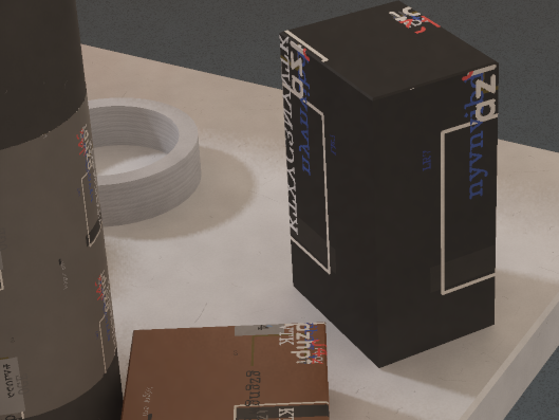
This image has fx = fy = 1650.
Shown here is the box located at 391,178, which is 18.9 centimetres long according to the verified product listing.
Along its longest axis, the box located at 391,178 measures 18.9 centimetres.
